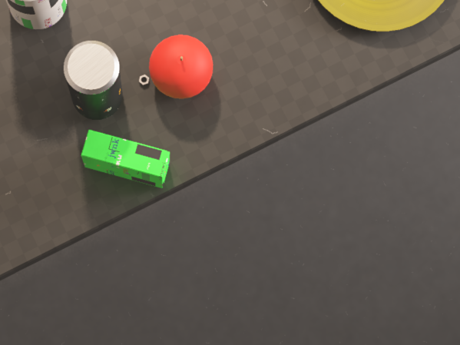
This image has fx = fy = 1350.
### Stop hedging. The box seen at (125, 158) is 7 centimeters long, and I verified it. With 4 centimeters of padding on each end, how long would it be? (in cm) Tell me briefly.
It works out to 15 centimeters.

